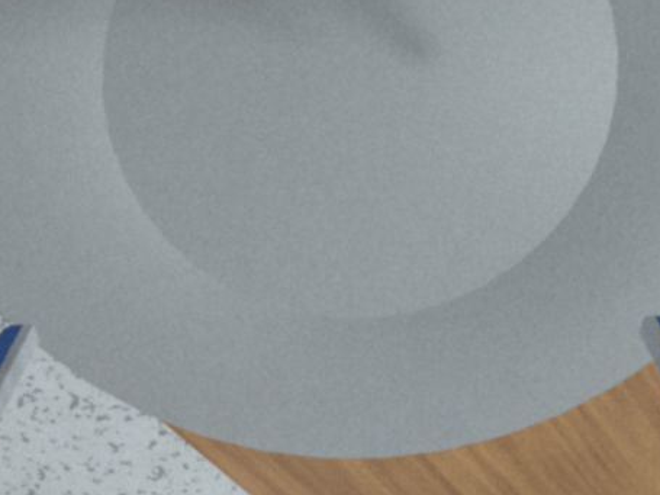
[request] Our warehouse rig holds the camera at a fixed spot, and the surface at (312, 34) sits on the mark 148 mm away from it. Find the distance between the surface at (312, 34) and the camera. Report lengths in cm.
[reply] 14.8 centimetres.
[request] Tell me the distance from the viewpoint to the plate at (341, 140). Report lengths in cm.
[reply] Roughly 16.1 centimetres.
